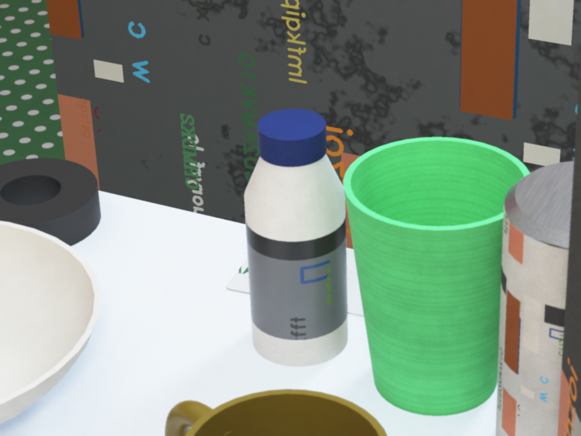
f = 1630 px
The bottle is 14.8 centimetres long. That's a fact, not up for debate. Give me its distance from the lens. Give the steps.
True size ≈ 14.8 cm, as given
Edges: (290, 109), (302, 366)
Size in the image = √((302 - 290)² + (366 - 109)²) = 257 px
Distance = focal length × true size / size in the image = 1630 × 14.8 / 257 = 93.9 cm
